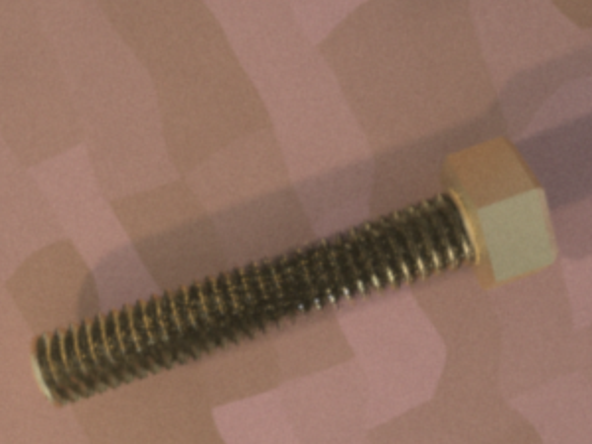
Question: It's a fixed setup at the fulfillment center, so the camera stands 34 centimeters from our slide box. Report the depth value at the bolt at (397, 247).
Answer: 19.2 centimeters

